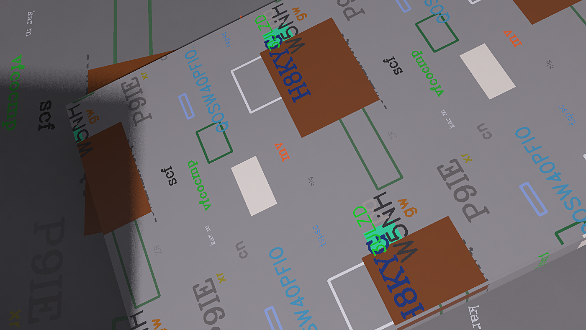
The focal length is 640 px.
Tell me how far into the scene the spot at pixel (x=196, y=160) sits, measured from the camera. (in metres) 0.271
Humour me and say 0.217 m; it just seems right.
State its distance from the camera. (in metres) 0.271
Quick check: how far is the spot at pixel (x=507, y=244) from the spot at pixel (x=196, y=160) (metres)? 0.128
